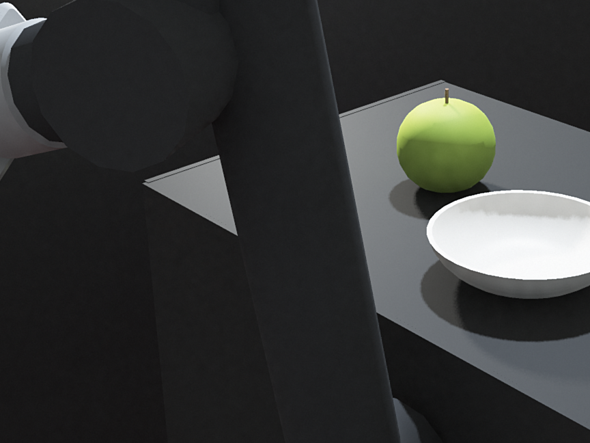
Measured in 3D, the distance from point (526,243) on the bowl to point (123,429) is 59 centimetres.
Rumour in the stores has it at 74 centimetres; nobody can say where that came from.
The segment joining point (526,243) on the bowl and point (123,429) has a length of 59 centimetres.
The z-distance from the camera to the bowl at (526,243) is 83 centimetres.
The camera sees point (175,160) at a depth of 122 centimetres.
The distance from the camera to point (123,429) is 129 centimetres.
